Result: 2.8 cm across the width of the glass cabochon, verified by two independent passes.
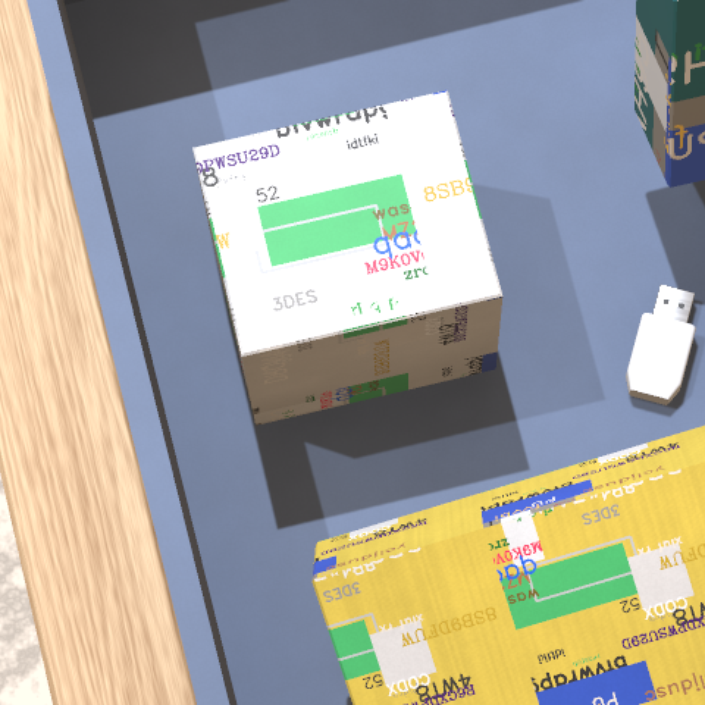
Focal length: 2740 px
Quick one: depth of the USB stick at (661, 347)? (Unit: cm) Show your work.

Real size ~ 1.9 cm
Opposite edges: (636, 337), (690, 351)
Size in pixels = sqrt((690 - 636)**2 + (351 - 337)**2) = 56 px
Distance = focal length * real size / size in pixels = 2740 * 1.9 / 56 = 93.0 cm
